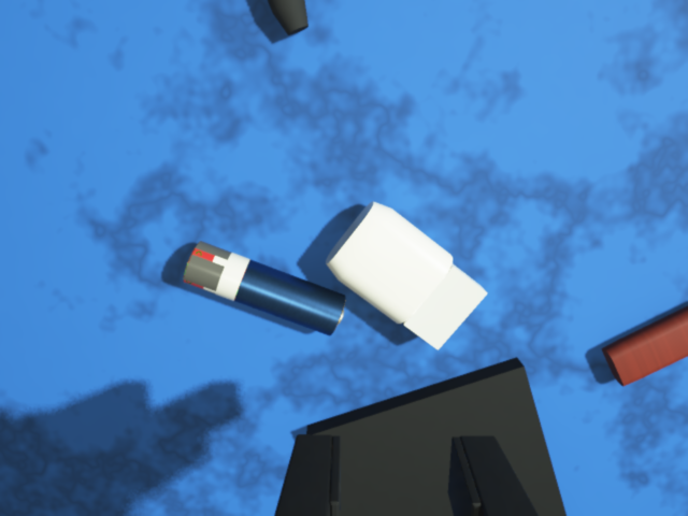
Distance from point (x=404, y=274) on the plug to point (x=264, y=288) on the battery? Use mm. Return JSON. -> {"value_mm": 43}
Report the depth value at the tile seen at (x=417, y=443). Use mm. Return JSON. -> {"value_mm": 189}
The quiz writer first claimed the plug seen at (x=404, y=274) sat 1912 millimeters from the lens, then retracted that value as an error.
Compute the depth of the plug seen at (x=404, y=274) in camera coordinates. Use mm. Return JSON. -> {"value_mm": 165}
